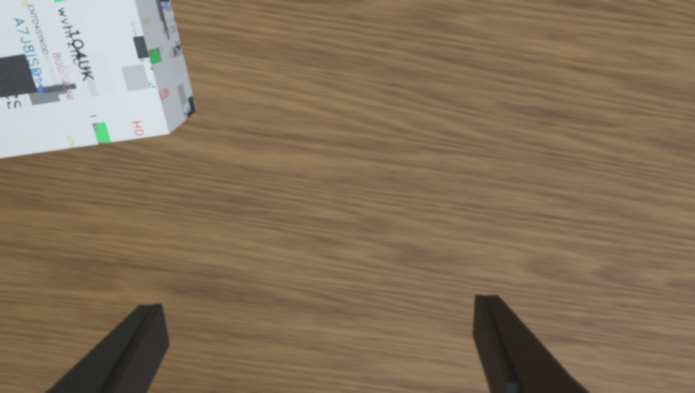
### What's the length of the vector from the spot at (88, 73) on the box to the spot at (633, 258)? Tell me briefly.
About 12.7 in, straight-line.

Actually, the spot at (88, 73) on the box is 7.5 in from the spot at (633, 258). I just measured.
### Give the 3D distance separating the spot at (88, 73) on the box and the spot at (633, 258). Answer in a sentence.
It comes to 7.5 in.

